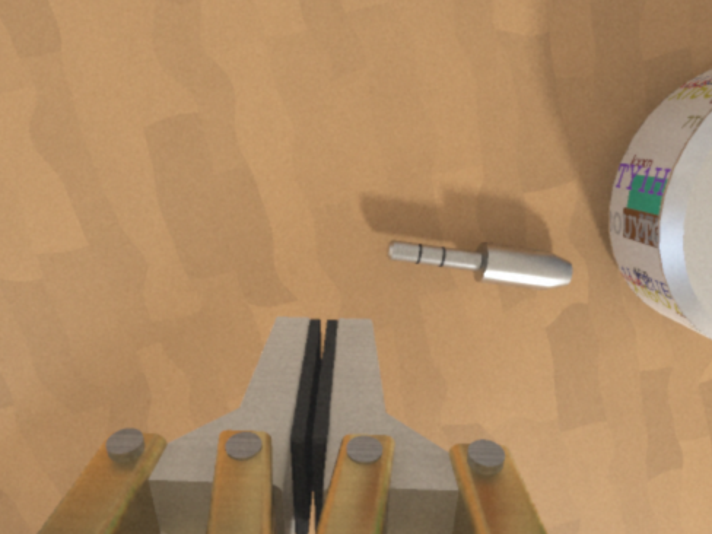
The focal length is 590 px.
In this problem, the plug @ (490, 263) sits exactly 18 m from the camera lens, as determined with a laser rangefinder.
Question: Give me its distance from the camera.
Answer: It looks closer to 18 centimetres, so I'd double-check that 18 m.

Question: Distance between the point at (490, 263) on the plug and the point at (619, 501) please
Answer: 11.6 centimetres

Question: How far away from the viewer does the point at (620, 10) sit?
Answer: 18 centimetres

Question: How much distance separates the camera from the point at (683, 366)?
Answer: 21.1 centimetres

